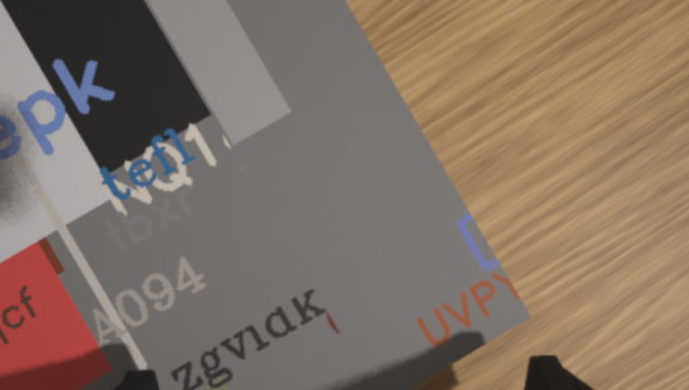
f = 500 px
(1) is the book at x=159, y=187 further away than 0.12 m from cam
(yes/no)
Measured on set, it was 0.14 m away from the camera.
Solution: Yes
